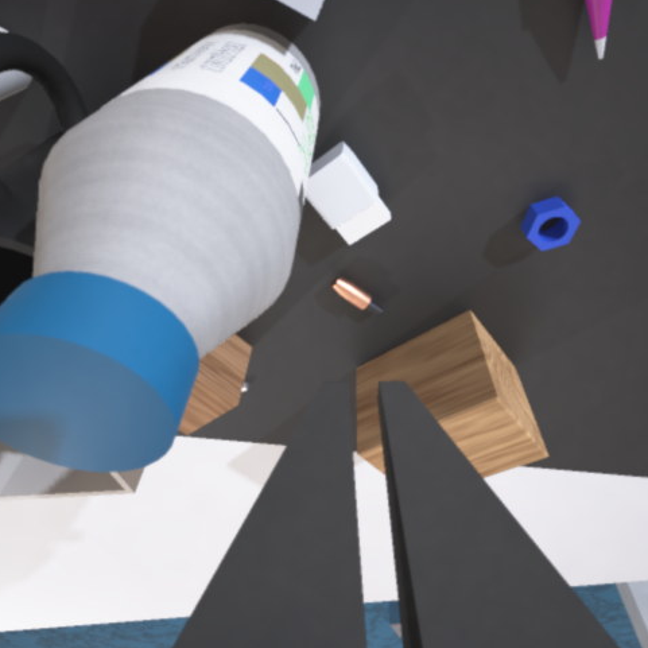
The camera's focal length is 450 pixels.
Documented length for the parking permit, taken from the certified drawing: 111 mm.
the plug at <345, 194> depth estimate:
185 mm
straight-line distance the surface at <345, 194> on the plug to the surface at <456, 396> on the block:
105 mm
